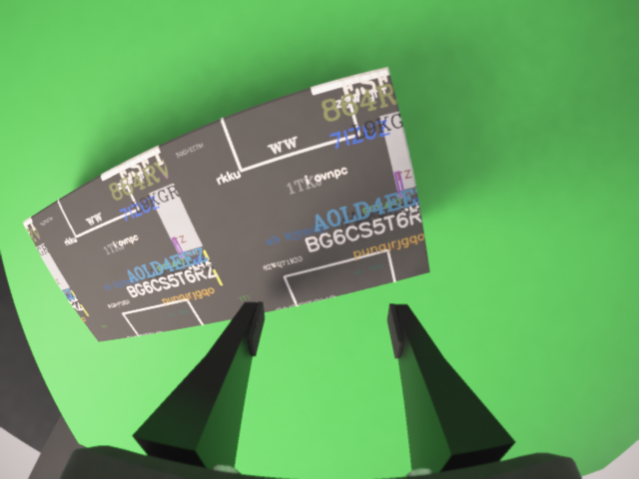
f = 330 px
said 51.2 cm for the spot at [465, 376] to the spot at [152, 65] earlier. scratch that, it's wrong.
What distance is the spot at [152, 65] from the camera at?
~12.4 cm

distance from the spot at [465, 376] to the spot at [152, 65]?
~28.3 cm

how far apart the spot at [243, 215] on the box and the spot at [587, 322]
~27.2 cm

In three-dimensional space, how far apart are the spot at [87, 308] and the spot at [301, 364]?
~13.8 cm

